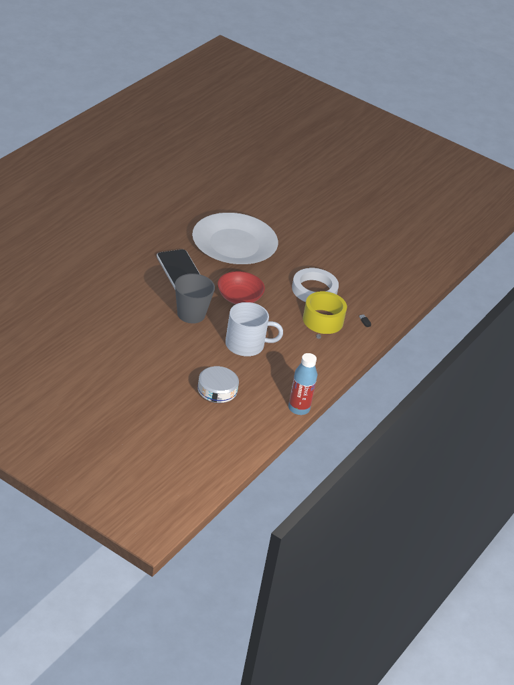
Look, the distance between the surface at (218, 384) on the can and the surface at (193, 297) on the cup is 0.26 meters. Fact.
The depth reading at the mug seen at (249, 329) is 2.62 meters.
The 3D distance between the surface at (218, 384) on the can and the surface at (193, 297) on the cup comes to 0.26 meters.
